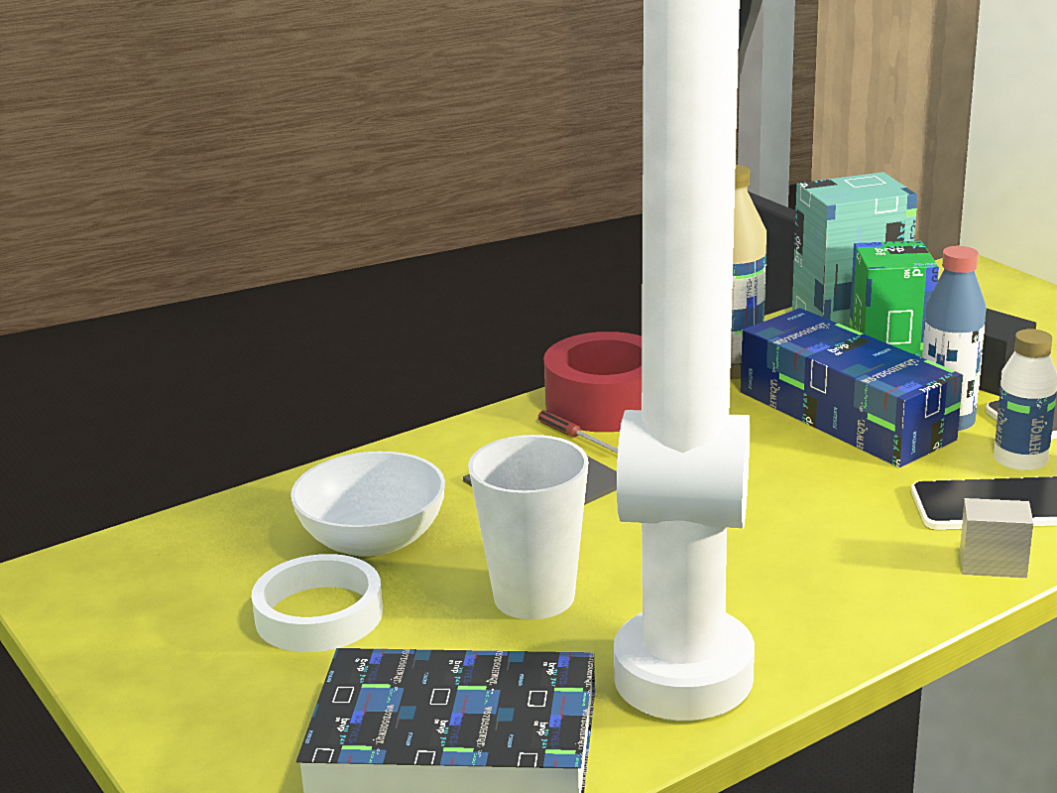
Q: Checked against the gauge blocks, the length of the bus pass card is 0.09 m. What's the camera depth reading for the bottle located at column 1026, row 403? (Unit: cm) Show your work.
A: Physical size: about 12.1 cm
Edge pixels: (1019, 468), (1035, 329)
Size in the image = sqrt((1035 - 1019)^2 + (468 - 329)^2) = 140 px
Focal length: about 1620 px
Depth = focal length * physical size / size in the image = 1620 * 12.1 / 140 = 140.0 cm
